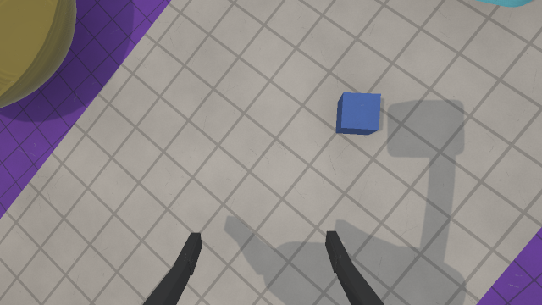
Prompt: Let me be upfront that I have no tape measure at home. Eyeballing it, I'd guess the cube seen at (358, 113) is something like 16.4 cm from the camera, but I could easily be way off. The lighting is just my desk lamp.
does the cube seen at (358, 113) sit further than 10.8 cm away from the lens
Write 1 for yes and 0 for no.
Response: 1

